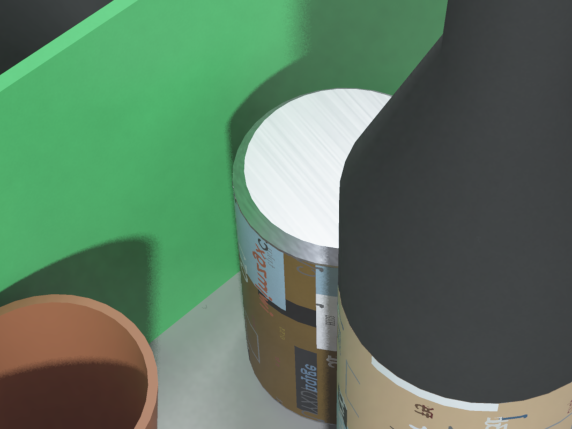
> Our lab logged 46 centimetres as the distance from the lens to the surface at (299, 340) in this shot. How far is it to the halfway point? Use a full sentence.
It works out to 23 centimetres.
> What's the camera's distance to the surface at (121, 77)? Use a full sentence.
Measured from the camera, the surface at (121, 77) is 41.8 centimetres away.
